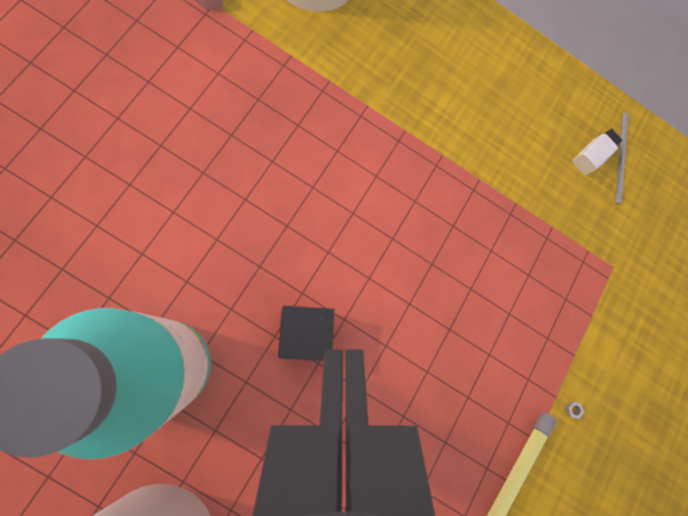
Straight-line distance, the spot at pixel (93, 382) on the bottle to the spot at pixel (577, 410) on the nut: 29.2 cm.
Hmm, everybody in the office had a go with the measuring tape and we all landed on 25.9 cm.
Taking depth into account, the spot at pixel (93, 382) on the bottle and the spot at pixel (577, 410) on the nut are 25.9 cm apart.
